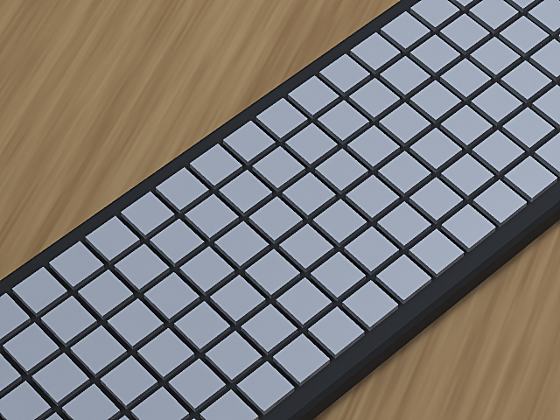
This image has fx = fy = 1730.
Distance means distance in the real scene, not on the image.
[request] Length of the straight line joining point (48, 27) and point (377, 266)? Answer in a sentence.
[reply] From point (48, 27) to point (377, 266) it is 20.8 cm.
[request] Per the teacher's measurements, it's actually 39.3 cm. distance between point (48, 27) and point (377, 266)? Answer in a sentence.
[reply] Taking depth into account, point (48, 27) and point (377, 266) are 39.3 cm apart.
